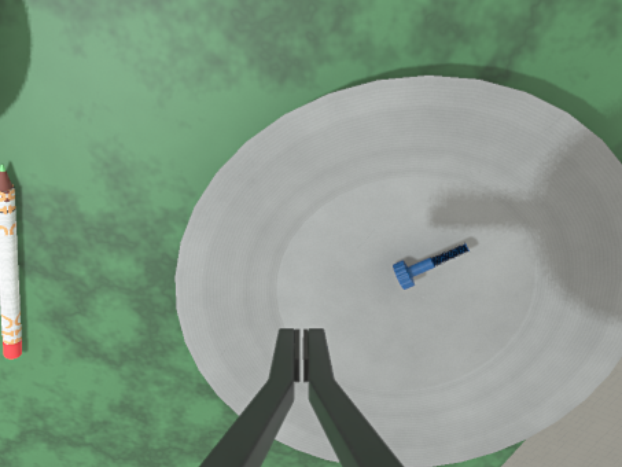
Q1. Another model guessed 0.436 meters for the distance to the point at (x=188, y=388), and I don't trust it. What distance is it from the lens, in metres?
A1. Roughly 0.332 meters

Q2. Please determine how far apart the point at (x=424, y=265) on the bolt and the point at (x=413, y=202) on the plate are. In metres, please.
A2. Roughly 0.033 meters

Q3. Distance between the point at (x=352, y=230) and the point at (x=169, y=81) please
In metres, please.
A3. Roughly 0.112 meters

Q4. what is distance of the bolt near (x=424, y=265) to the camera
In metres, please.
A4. Roughly 0.27 meters

